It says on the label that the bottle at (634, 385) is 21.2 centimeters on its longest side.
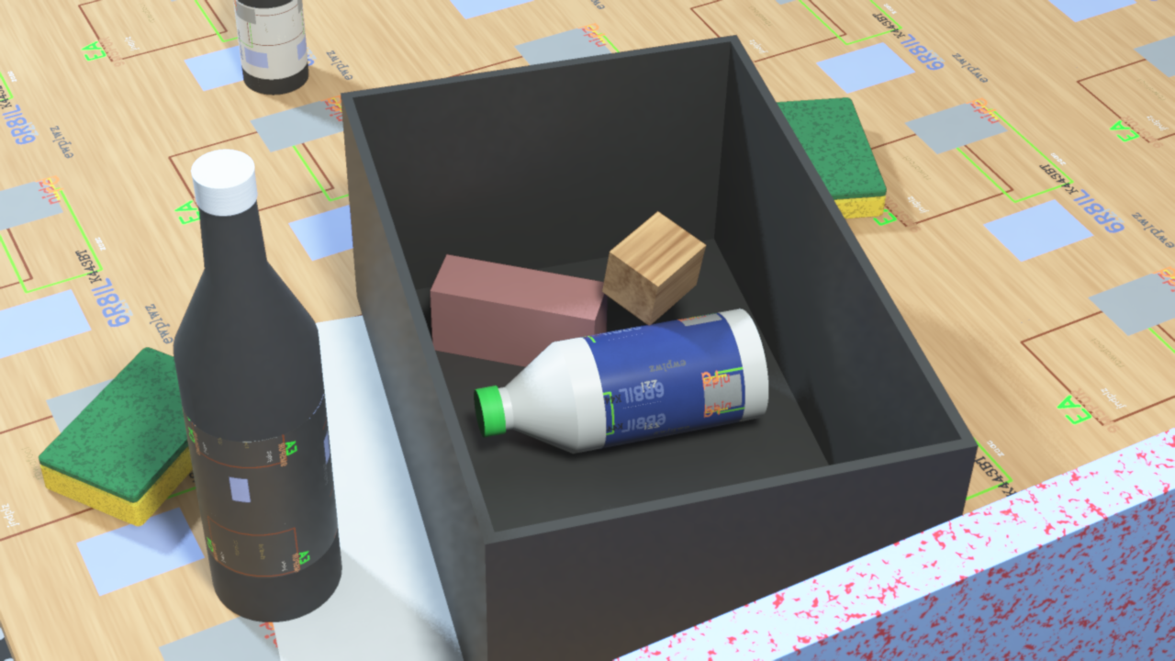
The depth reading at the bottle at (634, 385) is 139.1 centimeters.
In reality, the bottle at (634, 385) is 8 centimeters wide.
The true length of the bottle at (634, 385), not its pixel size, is 21.2 centimeters.
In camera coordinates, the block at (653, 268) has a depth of 140.6 centimeters.
